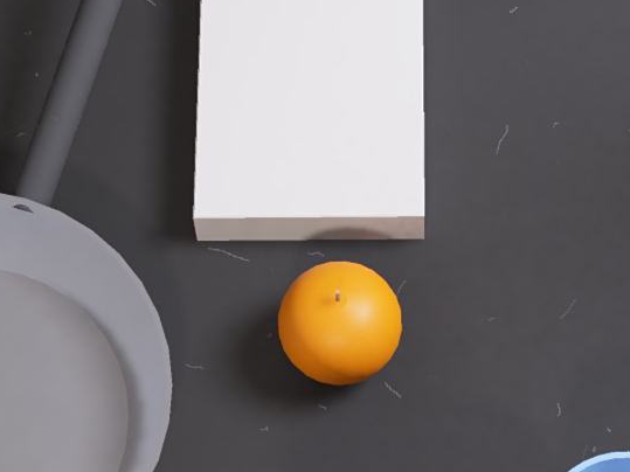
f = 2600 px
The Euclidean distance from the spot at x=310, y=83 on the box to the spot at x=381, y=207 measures 0.09 meters.
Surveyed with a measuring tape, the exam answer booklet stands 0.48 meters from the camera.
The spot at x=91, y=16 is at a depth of 1.43 meters.
